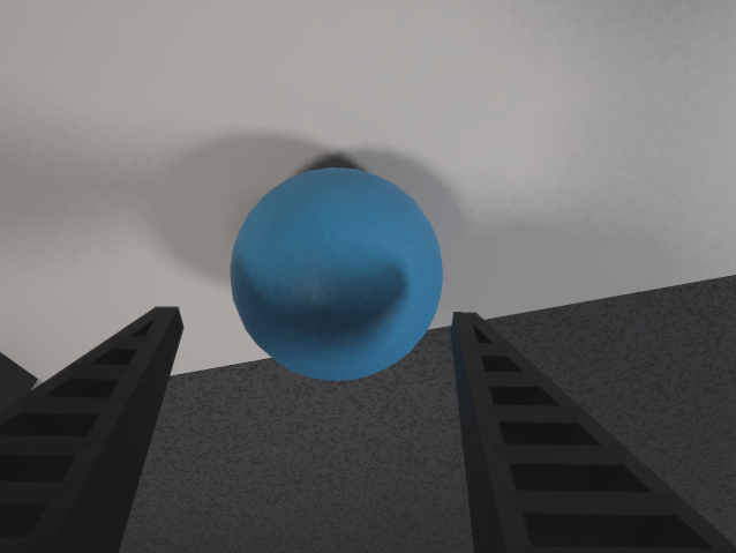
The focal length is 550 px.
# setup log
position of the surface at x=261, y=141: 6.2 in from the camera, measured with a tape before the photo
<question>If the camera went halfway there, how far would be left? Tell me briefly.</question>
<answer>It works out to 3.1 in.</answer>
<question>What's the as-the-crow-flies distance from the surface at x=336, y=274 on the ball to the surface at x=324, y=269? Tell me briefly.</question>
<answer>It comes to 0.1 in.</answer>
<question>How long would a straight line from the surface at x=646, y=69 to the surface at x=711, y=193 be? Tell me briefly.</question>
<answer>I get 1.8 in.</answer>
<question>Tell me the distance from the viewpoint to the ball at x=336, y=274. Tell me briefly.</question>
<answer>4.8 in from the camera.</answer>
